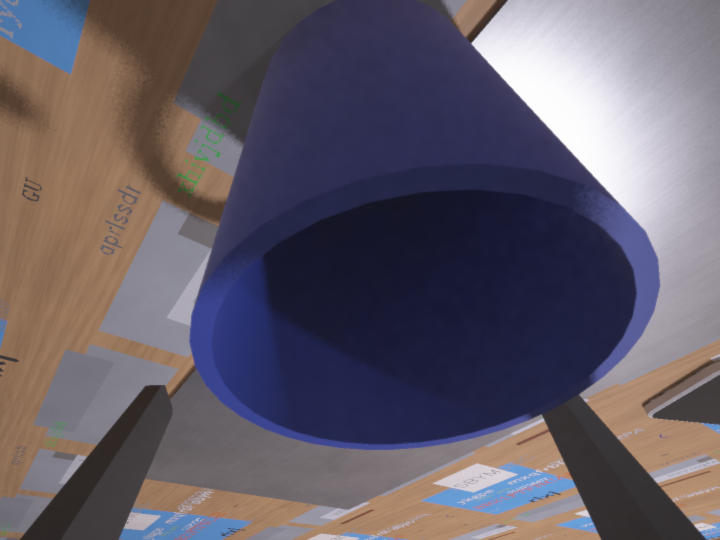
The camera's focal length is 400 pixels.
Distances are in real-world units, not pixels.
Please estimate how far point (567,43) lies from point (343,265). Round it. Looks like 9 cm.
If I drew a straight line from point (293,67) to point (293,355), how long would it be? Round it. Somewhere around 6 cm.
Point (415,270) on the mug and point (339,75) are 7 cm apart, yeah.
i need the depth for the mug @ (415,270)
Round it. 12 cm from the camera.
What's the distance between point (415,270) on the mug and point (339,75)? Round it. It's 7 cm, as stated.
